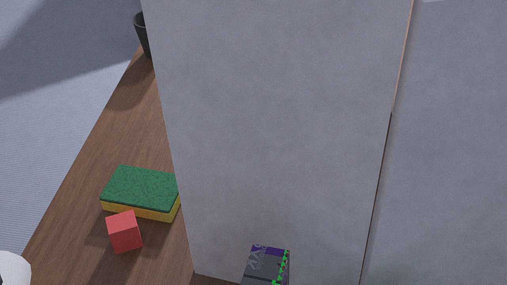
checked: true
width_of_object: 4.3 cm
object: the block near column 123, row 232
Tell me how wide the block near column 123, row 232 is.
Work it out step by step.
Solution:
Physical span = 4.3 cm (as stated)
So the width is 4.3 cm.
